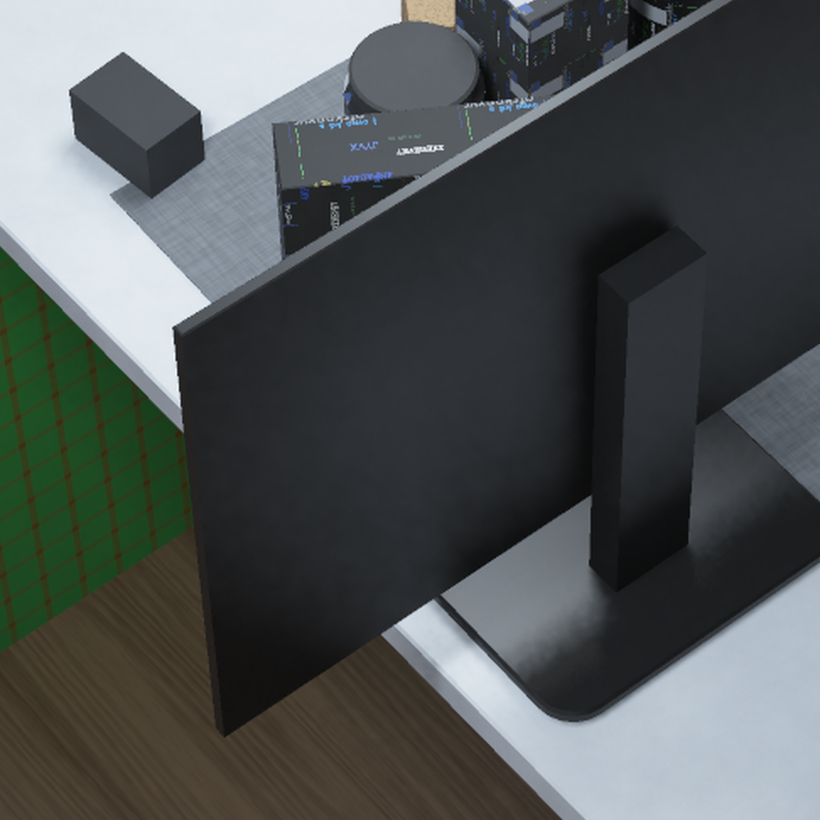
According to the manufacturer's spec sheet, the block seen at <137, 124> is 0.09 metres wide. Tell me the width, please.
0.09 metres

